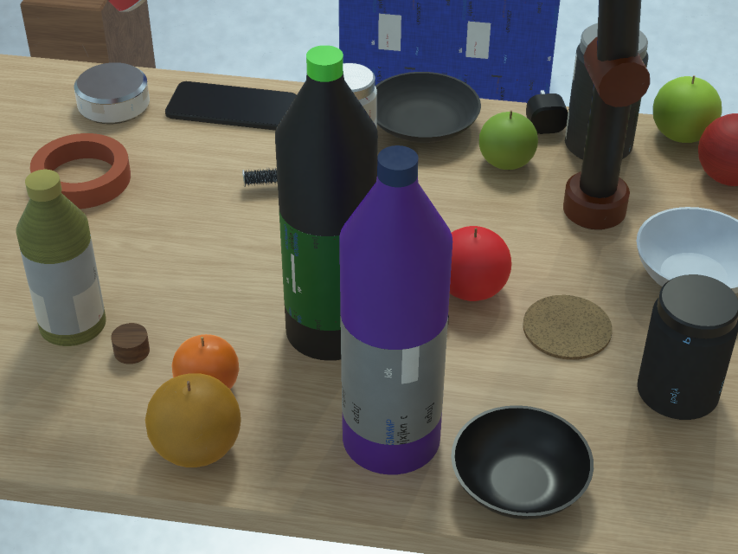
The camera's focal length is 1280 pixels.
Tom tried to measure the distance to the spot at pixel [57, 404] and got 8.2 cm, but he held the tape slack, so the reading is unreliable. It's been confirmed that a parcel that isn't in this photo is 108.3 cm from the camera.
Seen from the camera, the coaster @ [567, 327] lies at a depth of 124.6 cm.
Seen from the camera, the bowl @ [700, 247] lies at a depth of 132.9 cm.
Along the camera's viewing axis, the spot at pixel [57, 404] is 117.5 cm out.
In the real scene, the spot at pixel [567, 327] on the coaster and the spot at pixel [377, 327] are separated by 31.1 cm, point to point.
